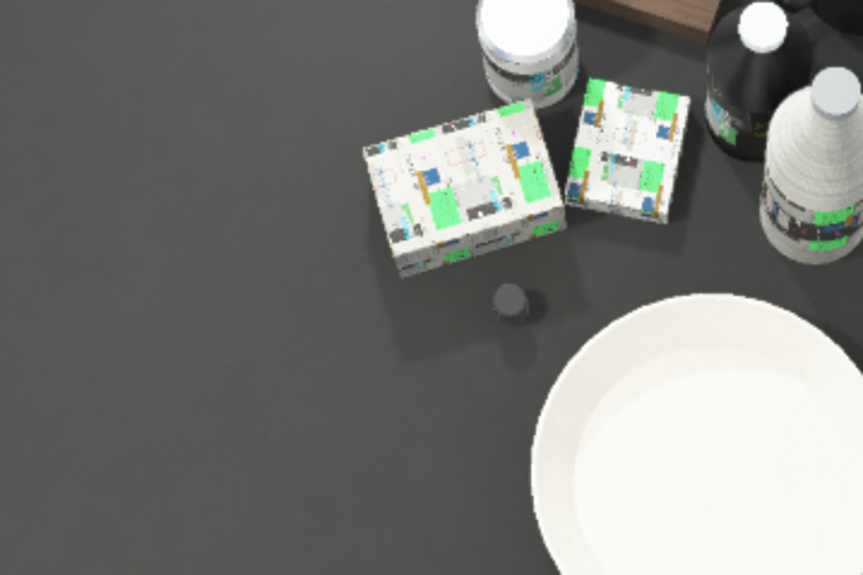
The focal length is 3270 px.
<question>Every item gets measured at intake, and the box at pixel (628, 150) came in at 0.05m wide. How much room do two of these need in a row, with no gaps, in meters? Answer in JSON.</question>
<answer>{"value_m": 0.1}</answer>
